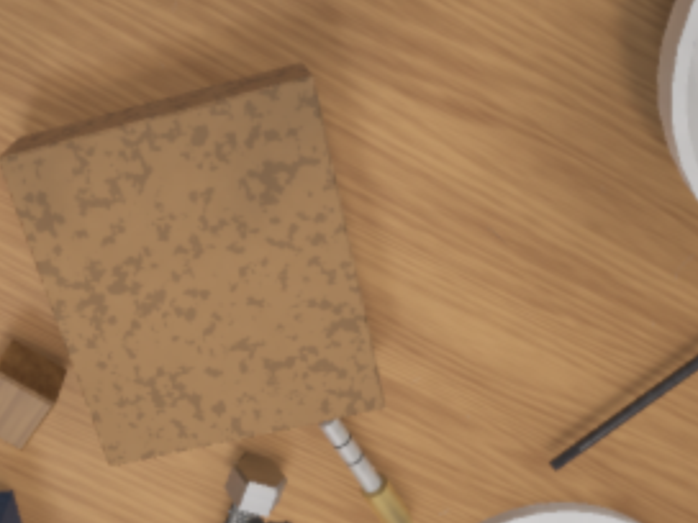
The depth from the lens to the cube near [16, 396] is 0.189 metres.
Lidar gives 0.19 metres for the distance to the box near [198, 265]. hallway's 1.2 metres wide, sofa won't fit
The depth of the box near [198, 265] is 0.19 metres.
